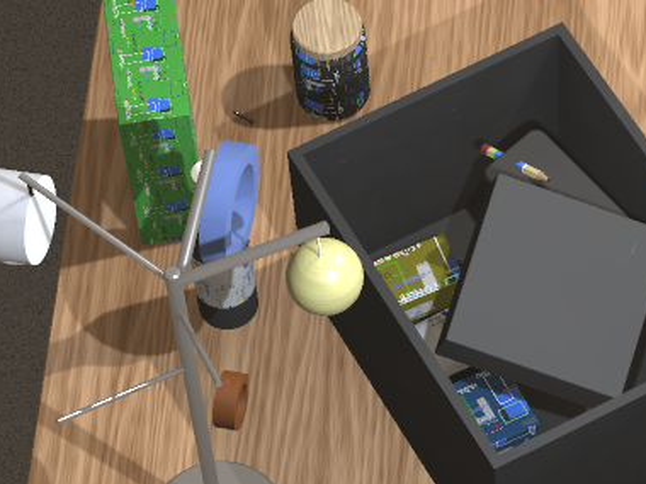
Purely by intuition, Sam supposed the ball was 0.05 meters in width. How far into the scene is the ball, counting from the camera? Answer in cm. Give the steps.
Real size ≈ 6.5 cm
Edges: (286, 276), (362, 276)
Apparent size = 362 − 286 = 76 px
Focal length ≈ 3400 px
Distance = focal length × real size / apparent size = 3400 × 6.5 / 76 = 290.8 cm
